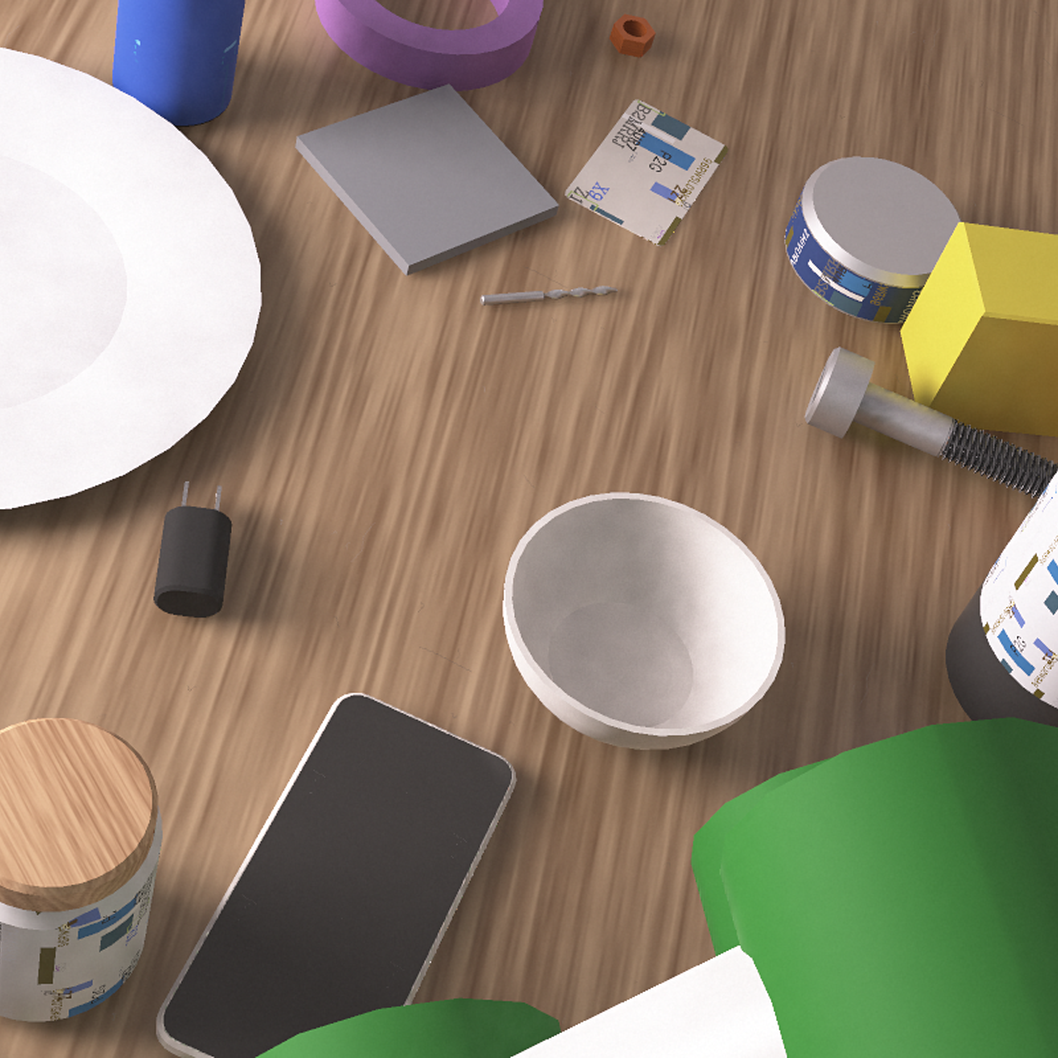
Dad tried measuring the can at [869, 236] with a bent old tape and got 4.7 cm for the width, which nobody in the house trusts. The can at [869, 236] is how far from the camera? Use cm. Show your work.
Actual size ≈ 7.3 cm
Edges: (799, 197), (931, 272)
Size in pixels = √((931 - 799)² + (272 - 197)²) = 152 px
Focal length ≈ 2100 px
Depth = focal length · actual size / size in pixels = 2100 · 7.3 / 152 = 100.9 cm
